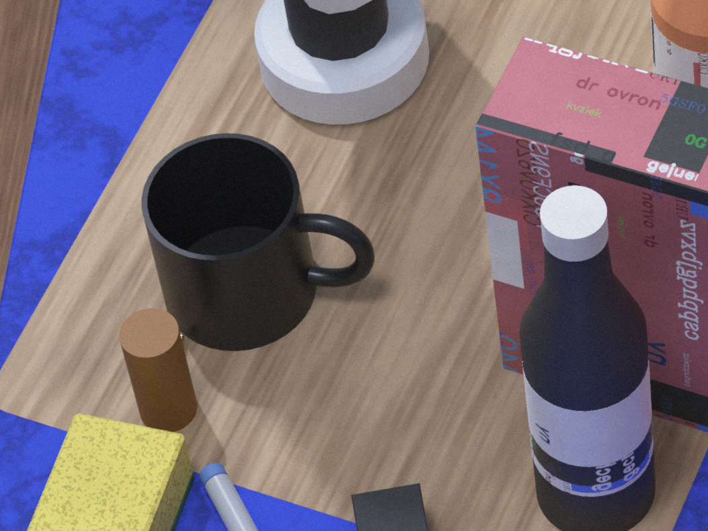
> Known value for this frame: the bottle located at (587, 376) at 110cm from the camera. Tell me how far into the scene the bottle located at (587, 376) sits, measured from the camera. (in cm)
110cm
